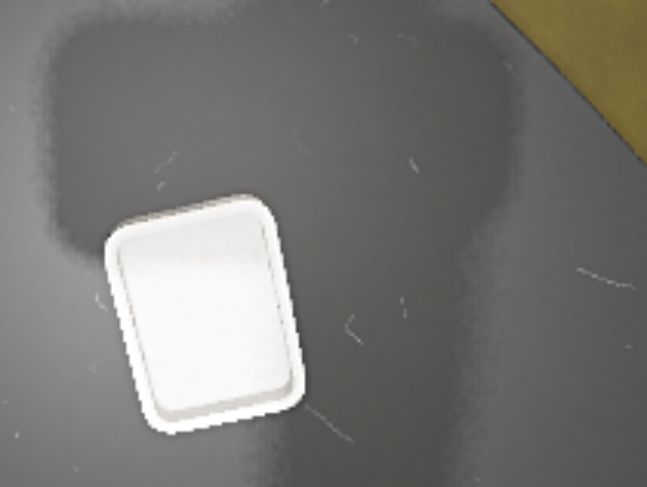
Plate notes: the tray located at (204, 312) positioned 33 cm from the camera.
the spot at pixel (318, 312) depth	34.2 cm.
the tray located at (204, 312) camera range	33 cm.
